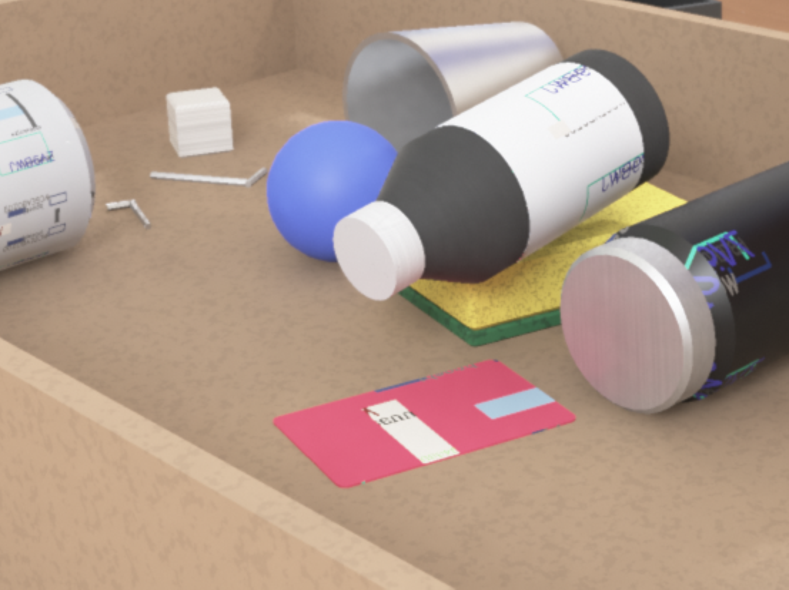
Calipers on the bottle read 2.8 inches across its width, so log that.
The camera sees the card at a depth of 31.1 inches.
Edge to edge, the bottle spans 2.8 inches.
